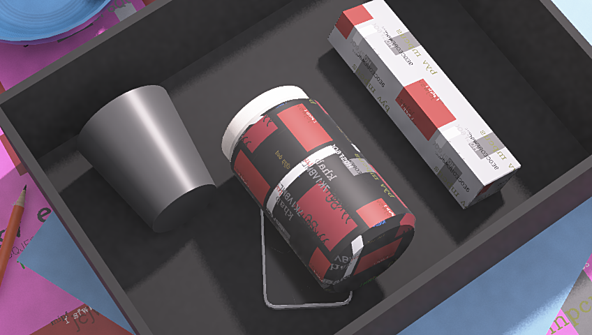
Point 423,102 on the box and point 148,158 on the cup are 226 millimetres apart.
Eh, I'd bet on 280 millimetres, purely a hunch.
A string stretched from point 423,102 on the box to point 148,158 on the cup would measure 226 millimetres.
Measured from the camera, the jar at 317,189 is 878 millimetres away.
